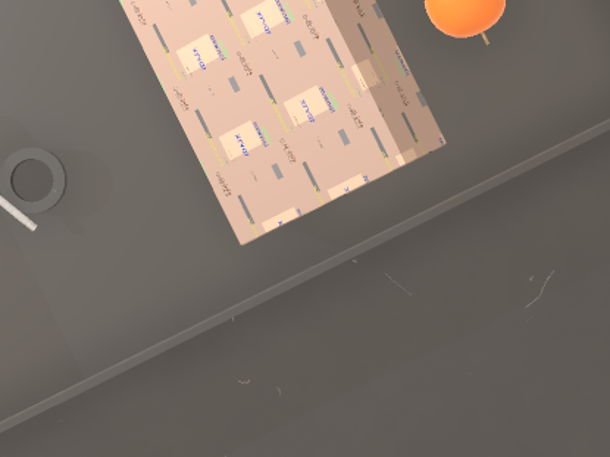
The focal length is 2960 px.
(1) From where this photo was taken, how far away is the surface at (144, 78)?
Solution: roughly 2.22m
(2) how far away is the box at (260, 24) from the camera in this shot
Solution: roughly 2.11m
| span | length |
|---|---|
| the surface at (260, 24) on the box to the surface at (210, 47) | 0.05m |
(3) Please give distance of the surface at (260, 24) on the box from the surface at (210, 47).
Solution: 0.05m
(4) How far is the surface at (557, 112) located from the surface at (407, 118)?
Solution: roughly 0.17m
